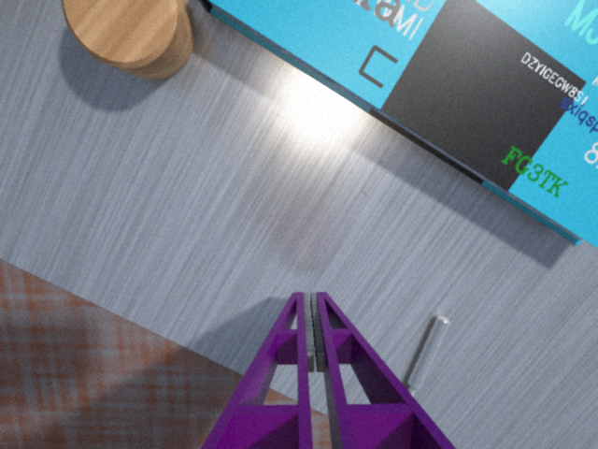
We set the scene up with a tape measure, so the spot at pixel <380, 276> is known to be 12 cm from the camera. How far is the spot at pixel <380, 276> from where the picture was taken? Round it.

The spot at pixel <380, 276> has a depth from the camera of 12 cm.

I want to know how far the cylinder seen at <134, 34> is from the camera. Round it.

The depth of the cylinder seen at <134, 34> is 8 cm.

